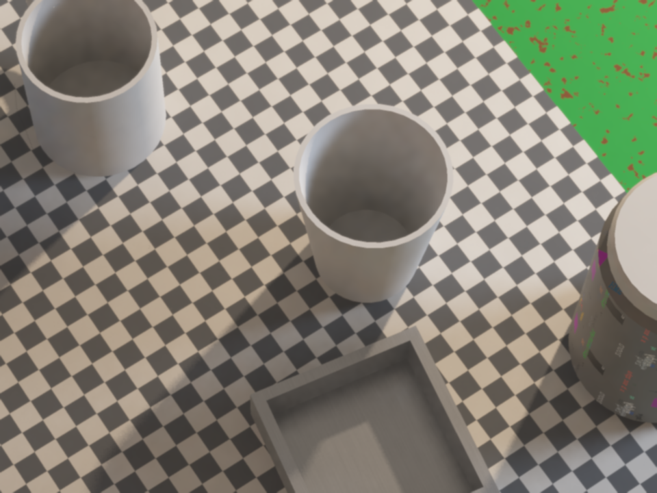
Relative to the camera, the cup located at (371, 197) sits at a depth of 119 centimeters.
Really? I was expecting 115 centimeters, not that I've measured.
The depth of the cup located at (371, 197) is 119 centimeters.
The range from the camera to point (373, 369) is 116 centimeters.
